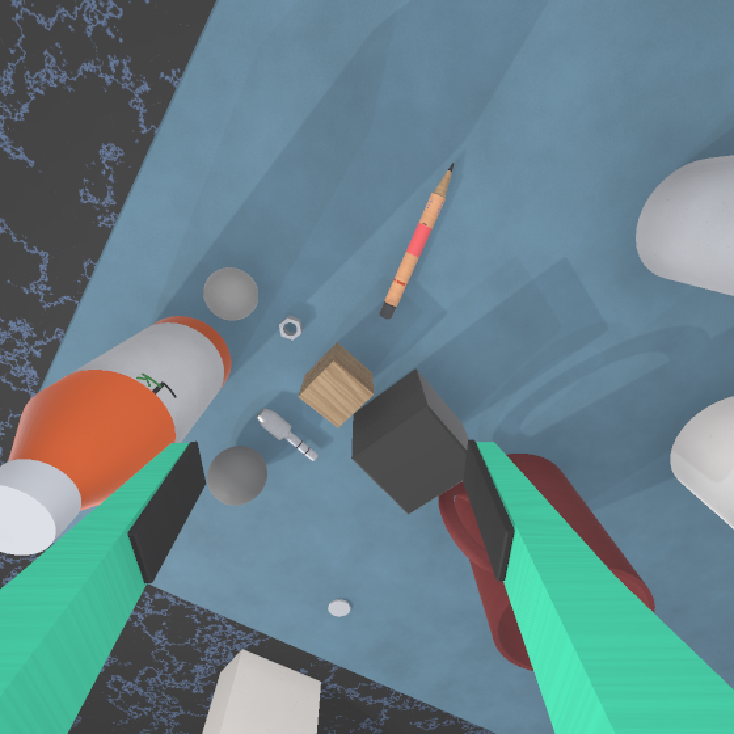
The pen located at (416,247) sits 23 cm from the camera.
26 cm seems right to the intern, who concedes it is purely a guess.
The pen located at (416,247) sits 23 cm from the camera.
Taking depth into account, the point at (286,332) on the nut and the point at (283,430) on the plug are 7 cm apart.
